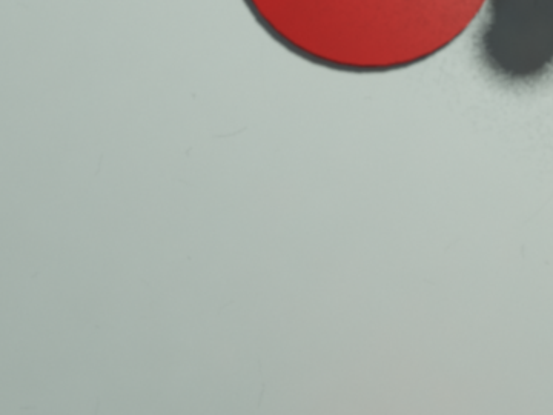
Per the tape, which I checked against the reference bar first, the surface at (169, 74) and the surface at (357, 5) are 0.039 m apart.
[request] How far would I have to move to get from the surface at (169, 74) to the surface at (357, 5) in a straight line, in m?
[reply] 0.039 m
